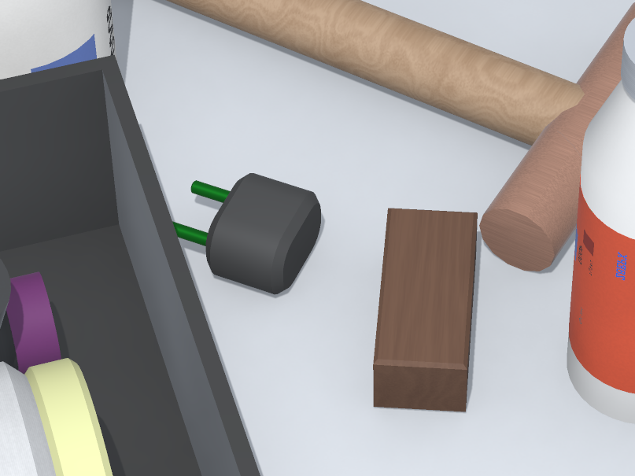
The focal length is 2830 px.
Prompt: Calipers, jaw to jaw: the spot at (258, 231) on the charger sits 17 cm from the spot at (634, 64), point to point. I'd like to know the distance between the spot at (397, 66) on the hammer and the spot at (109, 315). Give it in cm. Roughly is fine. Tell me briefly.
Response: 14 cm

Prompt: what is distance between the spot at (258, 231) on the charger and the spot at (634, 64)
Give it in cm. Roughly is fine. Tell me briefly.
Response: Straight line: 17 cm.

